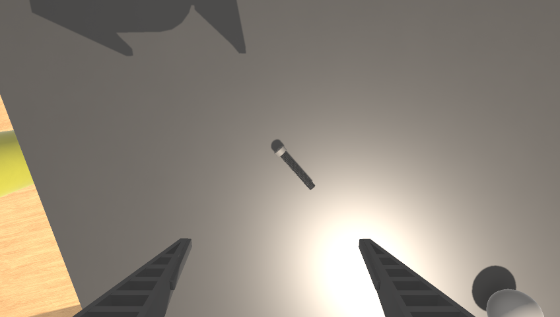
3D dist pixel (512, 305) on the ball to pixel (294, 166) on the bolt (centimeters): 21
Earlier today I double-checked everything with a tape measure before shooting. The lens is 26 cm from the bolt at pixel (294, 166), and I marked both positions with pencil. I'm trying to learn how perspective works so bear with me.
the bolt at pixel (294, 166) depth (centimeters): 26
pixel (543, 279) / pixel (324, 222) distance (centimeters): 21
